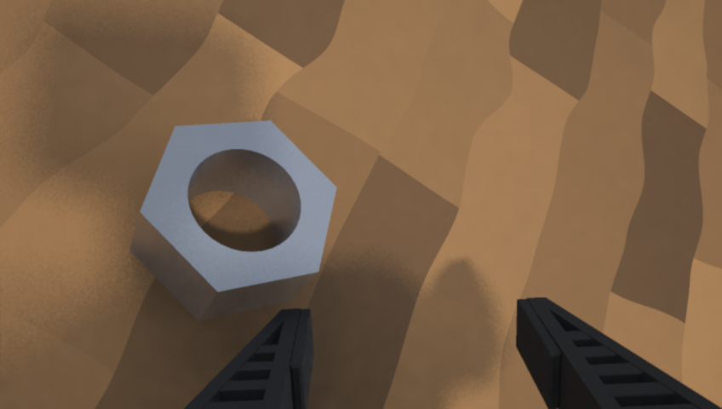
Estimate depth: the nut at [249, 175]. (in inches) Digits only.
5.8
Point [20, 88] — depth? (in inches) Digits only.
5.7
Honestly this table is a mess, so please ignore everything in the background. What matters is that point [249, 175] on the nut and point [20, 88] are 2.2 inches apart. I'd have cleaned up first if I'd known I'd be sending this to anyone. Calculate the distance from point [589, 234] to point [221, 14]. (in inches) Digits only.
5.2
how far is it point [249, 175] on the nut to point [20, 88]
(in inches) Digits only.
2.2
